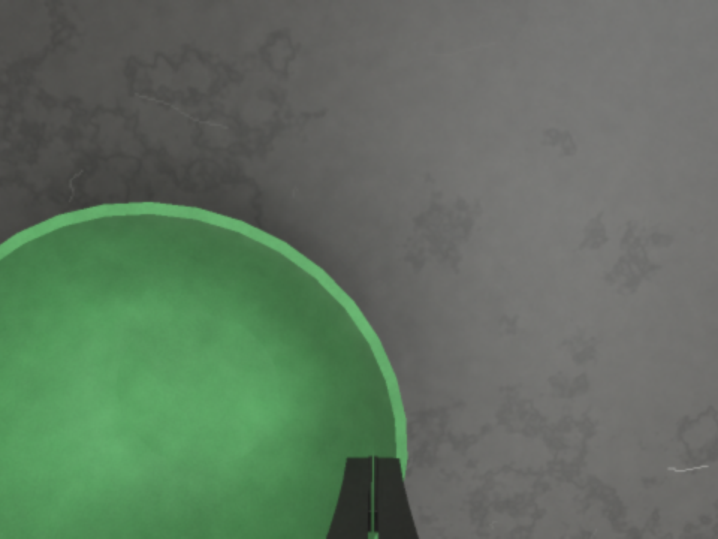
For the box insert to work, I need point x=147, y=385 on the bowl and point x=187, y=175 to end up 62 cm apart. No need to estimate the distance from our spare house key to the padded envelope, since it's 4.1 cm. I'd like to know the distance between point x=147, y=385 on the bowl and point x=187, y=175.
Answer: ~7.2 cm
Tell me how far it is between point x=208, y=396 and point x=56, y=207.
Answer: ~8 cm
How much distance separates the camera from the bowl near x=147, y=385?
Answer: ~21.2 cm
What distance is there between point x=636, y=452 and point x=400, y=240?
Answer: ~11.5 cm
